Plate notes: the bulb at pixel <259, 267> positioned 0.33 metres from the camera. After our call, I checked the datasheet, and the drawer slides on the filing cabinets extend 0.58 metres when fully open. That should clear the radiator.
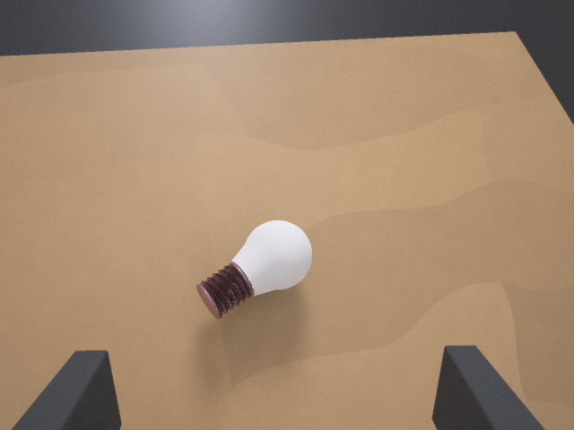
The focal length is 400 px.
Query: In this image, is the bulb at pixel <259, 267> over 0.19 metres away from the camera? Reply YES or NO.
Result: YES
